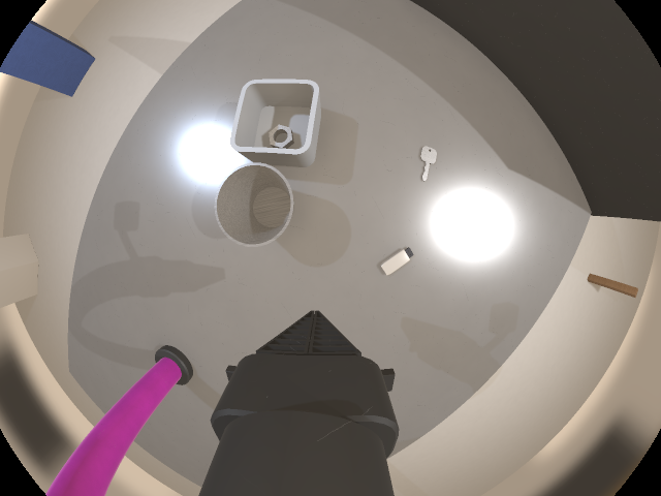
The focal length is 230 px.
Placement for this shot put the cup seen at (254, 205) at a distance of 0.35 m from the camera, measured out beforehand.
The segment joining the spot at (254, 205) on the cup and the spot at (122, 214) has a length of 0.321 m.
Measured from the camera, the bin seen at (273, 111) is 0.33 m away.
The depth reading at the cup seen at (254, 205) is 0.35 m.
